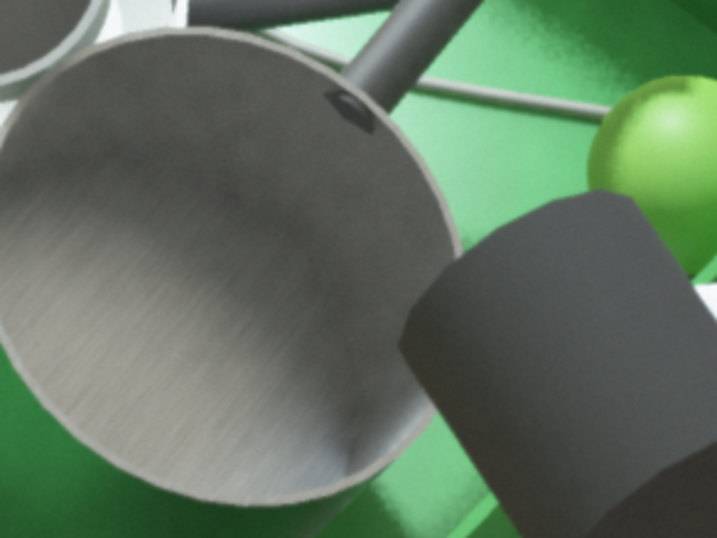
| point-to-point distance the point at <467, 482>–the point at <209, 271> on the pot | 0.12 m |
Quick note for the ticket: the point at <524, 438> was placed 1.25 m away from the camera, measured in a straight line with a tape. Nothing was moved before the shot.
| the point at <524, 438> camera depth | 1.25 m |
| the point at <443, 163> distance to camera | 1.77 m |
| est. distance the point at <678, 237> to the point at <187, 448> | 0.19 m |
